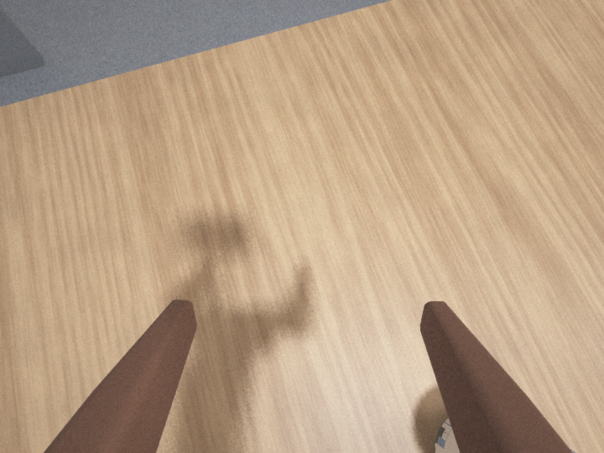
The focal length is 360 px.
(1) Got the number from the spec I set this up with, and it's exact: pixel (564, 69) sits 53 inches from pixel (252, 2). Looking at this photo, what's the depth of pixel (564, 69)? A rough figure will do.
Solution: The camera is 20 inches from pixel (564, 69).
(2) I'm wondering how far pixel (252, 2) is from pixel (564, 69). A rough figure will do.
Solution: 53 inches, going by the figure you gave.
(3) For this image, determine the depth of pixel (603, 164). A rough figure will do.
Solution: The depth is 18 inches.
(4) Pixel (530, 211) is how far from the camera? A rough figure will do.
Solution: That's 17 inches.
